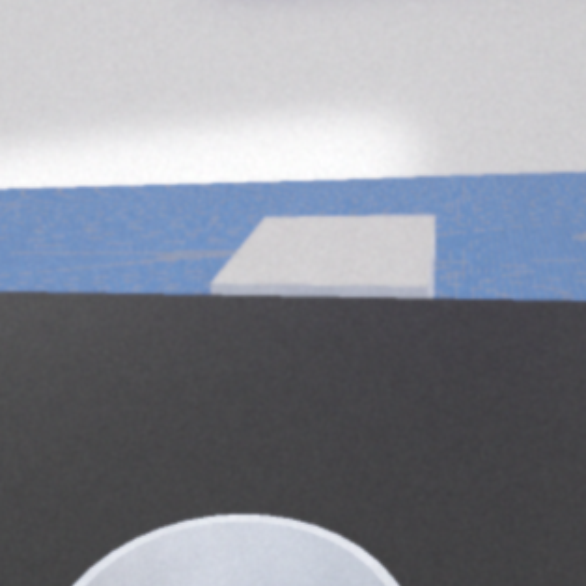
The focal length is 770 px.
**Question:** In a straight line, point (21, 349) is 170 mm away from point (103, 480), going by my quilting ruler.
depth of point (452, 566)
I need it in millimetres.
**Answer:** around 271 mm

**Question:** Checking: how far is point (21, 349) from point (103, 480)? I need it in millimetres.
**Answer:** 170 mm

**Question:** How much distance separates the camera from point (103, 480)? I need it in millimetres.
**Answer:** around 328 mm

